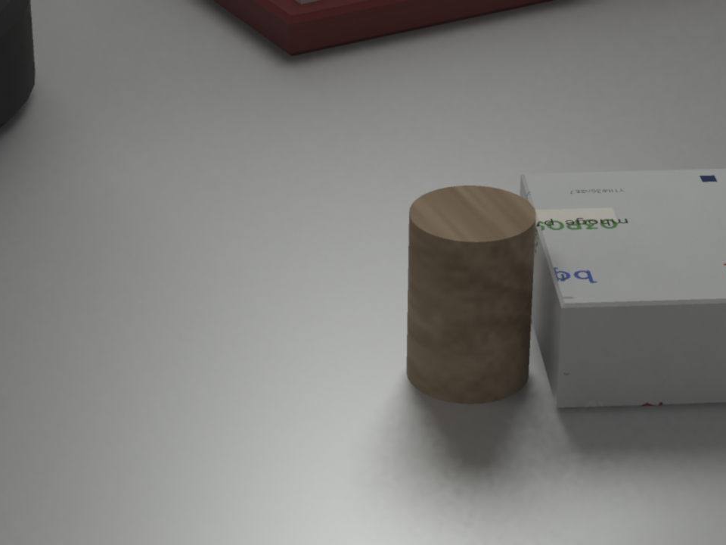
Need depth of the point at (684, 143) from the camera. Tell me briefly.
Roughly 68.4 centimetres from the viewpoint.
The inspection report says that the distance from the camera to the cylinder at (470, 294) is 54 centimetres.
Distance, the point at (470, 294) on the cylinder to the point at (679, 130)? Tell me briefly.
Straight line: 17.8 centimetres.
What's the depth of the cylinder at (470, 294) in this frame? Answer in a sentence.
The depth is 54 centimetres.
